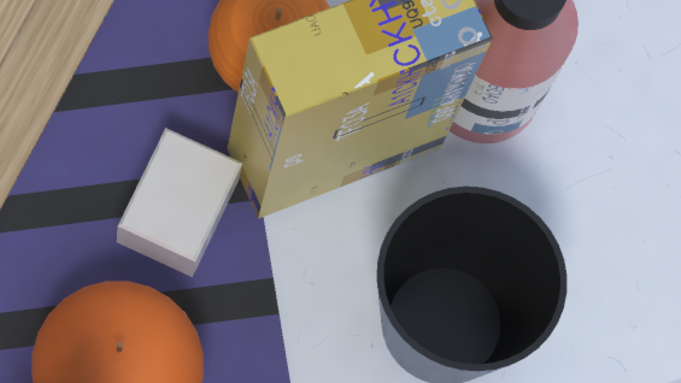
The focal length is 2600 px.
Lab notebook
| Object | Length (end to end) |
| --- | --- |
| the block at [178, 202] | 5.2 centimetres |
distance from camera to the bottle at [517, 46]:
102.4 centimetres.
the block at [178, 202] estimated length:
5.2 centimetres.
